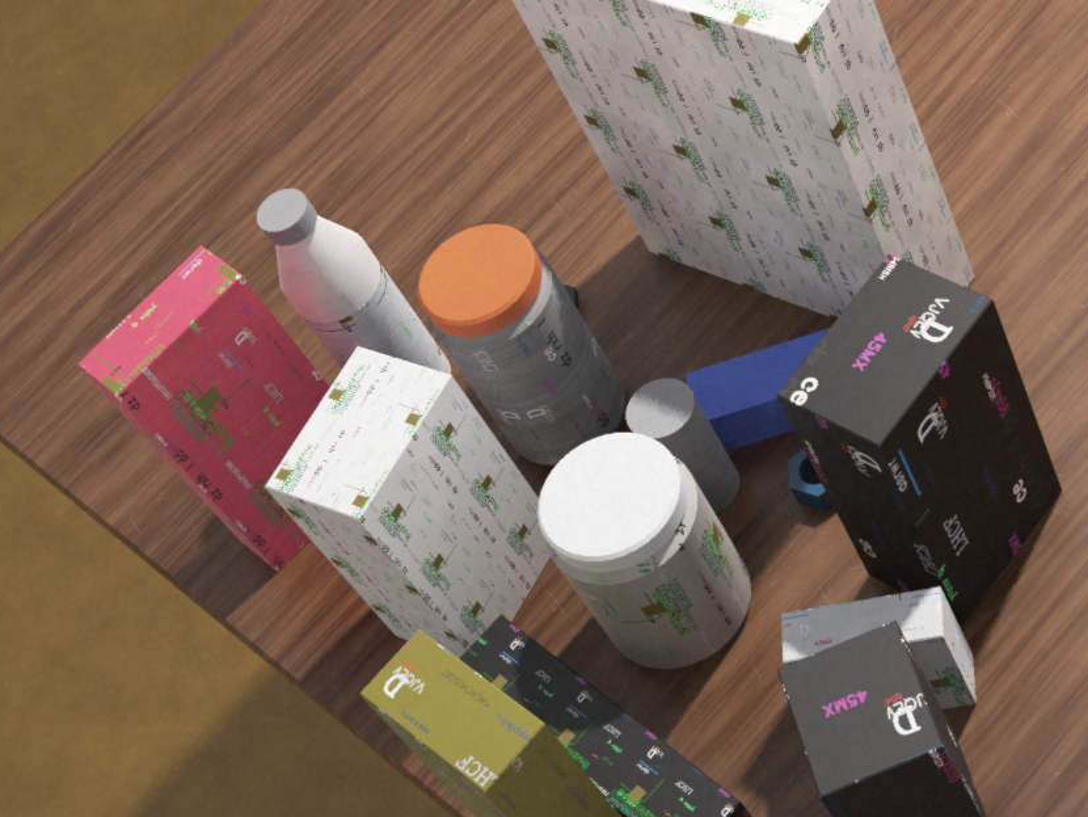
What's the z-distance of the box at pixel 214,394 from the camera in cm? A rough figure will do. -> 130
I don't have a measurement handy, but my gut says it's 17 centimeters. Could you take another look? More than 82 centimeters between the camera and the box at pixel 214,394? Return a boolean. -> true
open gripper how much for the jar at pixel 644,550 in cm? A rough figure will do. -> 8
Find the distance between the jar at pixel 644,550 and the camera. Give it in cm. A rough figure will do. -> 120
